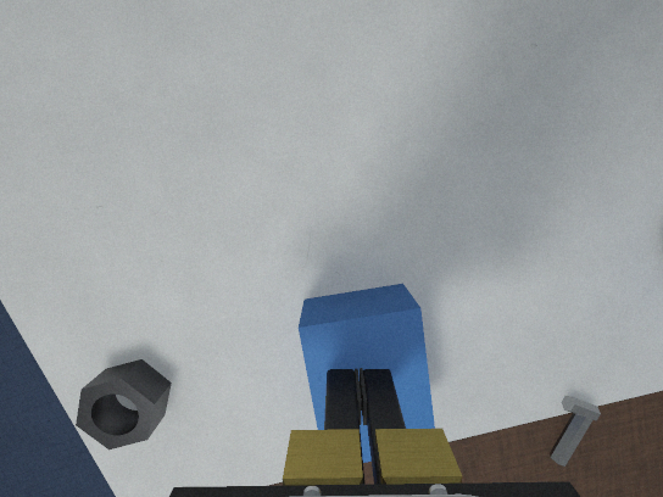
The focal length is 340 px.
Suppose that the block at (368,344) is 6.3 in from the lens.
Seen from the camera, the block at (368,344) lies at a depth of 6.3 in.
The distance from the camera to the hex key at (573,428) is 8.1 in.
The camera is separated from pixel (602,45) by 6.7 in.
